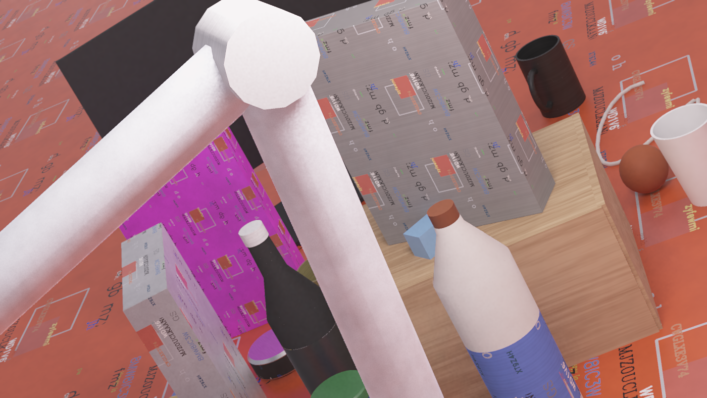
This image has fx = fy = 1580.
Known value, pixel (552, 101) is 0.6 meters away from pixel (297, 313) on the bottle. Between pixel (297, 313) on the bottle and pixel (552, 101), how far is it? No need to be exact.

Straight line: 0.6 meters.

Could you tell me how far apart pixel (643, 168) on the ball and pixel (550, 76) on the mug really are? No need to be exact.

0.3 meters

